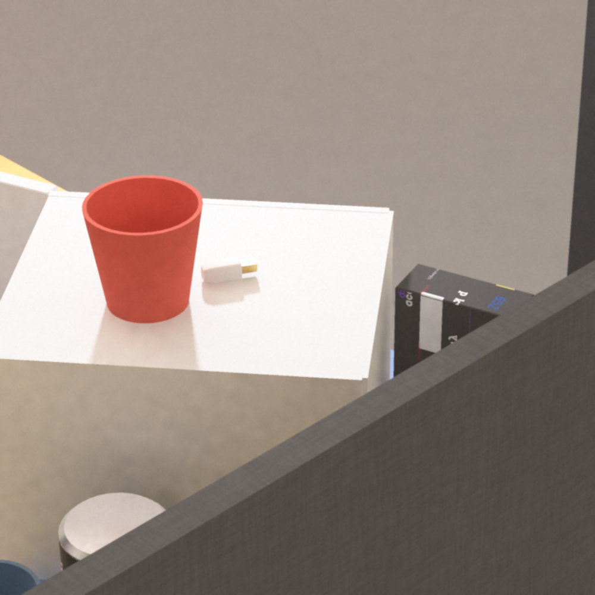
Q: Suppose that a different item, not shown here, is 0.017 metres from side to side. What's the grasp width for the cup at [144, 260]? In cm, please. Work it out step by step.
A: Depth ≈ 130.7 cm
Opposite edges: (89, 241), (195, 256)
Size in pixels = √((195 - 89)² + (256 - 241)²) = 107 px
Focal length ≈ 1950 px
Real size = depth · size in pixels / focal length = 130.7 · 107 / 1950 = 7.2 cm
